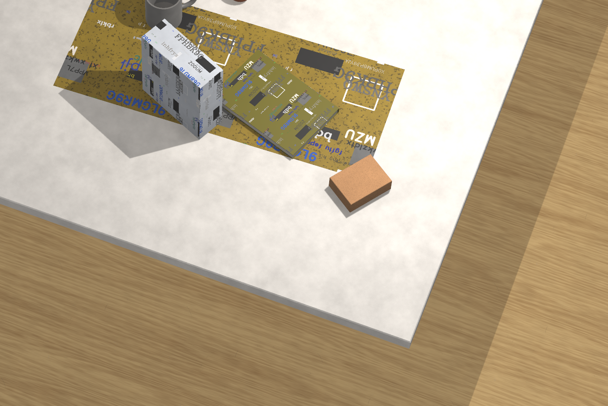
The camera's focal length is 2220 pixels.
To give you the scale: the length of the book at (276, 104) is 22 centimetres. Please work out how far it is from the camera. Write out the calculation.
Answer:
True size = 22.0 cm (from the question)
Edges: (233, 73), (316, 134)
Apparent size = sqrt((316 - 233)^2 + (134 - 73)^2) = 103 px
Depth = focal length * true size / apparent size = 2220 * 22.0 / 103 = 474.2 cm
